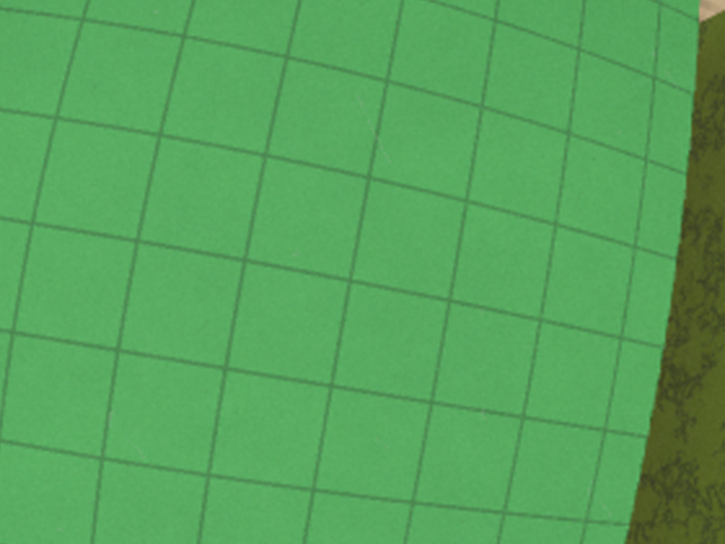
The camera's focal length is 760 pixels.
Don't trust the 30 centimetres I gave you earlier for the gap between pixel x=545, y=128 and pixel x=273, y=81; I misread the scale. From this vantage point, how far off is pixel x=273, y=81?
~27.8 centimetres.
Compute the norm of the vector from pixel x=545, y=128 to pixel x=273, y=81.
~11.1 centimetres.
